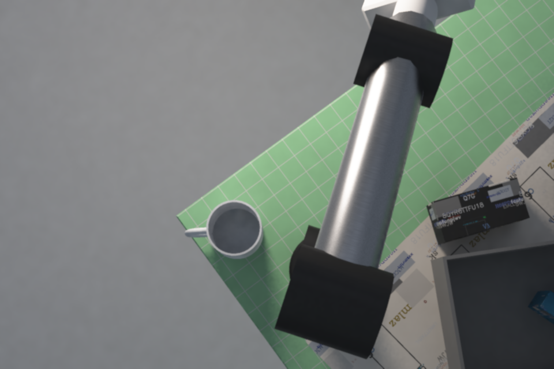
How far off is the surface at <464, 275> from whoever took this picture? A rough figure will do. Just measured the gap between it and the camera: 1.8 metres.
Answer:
1.8 metres
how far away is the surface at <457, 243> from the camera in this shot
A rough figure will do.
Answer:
1.8 metres
